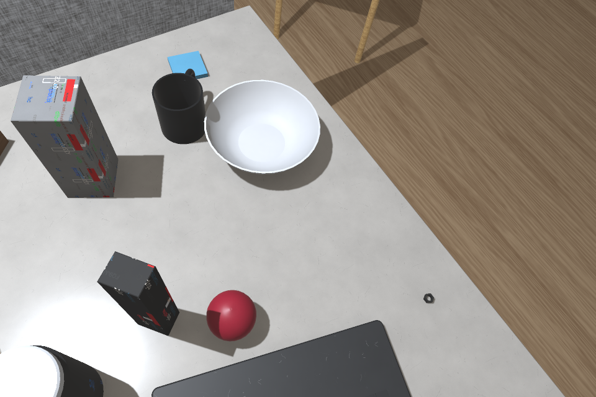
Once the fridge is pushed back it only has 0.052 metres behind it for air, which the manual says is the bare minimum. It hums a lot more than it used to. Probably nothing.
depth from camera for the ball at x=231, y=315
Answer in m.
Roughly 0.56 metres.

